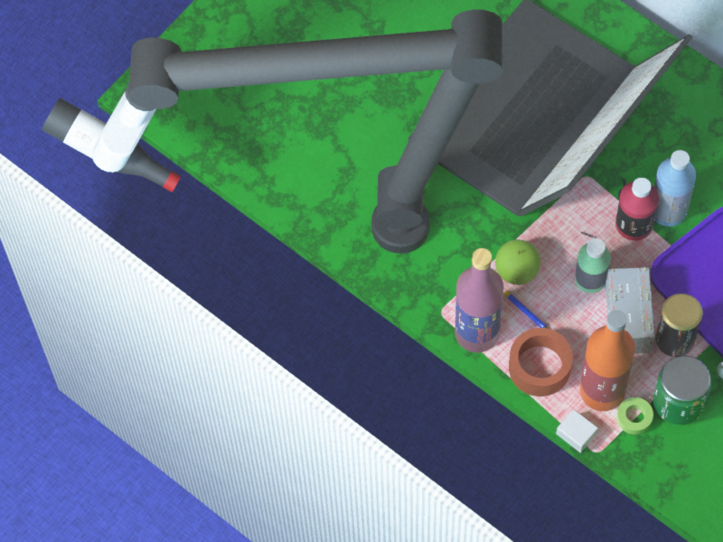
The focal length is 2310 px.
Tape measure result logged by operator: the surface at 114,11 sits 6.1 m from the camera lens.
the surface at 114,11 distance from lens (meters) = 6.1
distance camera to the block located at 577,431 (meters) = 4.45
